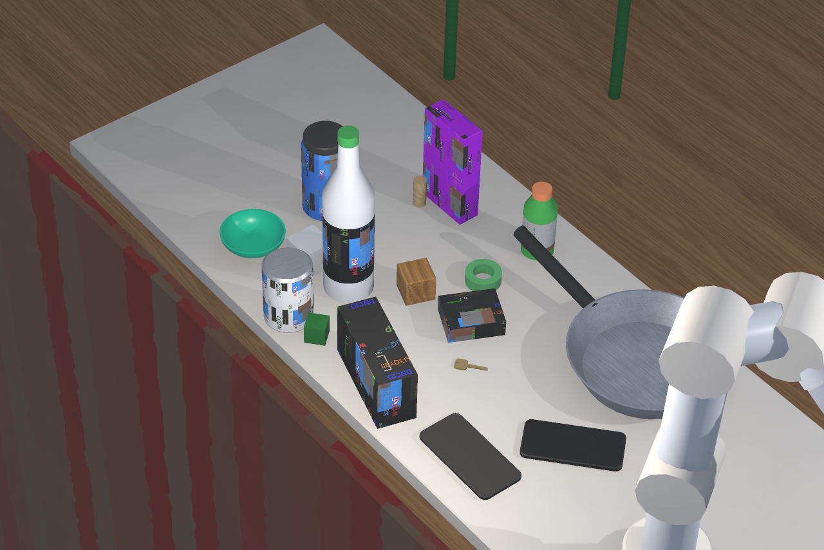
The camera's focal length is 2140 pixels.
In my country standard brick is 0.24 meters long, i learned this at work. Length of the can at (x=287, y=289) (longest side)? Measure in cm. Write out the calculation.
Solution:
Depth ≈ 311.8 cm
Endpoints: (286, 247), (289, 332)
Size in the image = √((289 - 286)² + (332 - 247)²) = 85 px
Real size = depth · size in the image / focal length = 311.8 · 85 / 2140 = 12.4 cm
